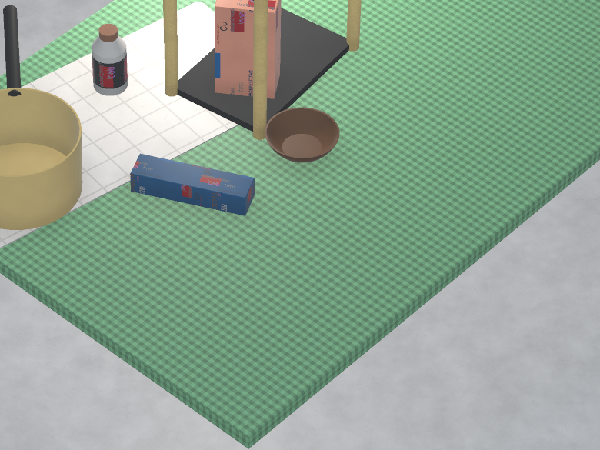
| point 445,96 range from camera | 433 cm |
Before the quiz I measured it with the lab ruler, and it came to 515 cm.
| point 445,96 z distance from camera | 515 cm |
